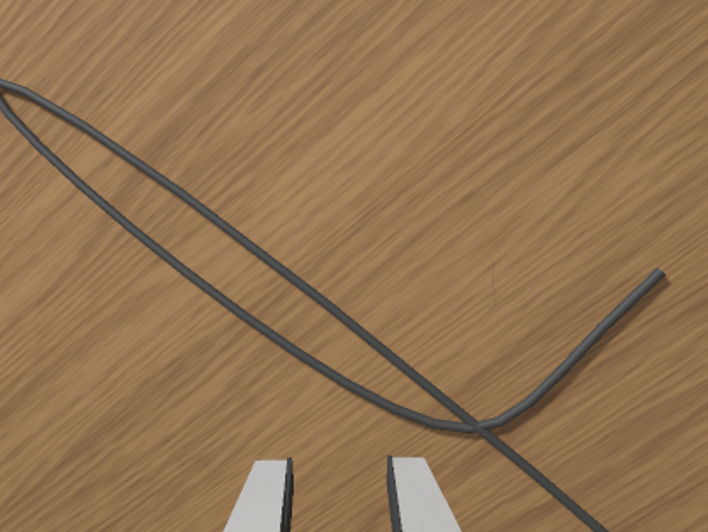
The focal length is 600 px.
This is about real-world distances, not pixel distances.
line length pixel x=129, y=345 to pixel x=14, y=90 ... 10.2 cm
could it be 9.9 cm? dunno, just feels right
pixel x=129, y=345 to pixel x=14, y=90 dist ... 10.2 cm
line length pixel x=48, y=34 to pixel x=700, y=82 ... 22 cm
